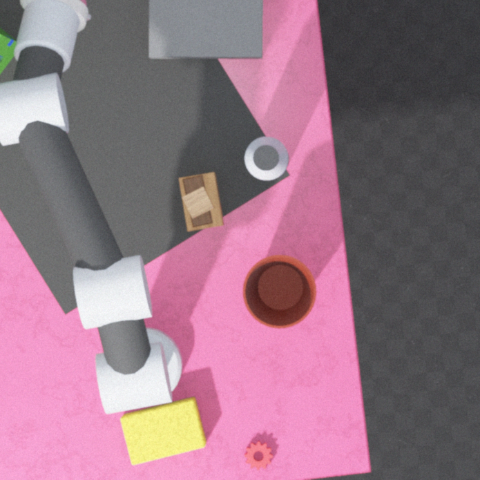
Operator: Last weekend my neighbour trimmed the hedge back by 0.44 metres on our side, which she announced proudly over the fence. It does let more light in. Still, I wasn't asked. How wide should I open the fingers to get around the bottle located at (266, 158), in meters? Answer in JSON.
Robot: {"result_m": 0.05}
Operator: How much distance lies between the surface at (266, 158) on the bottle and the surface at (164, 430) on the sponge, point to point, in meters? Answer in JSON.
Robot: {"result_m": 0.37}
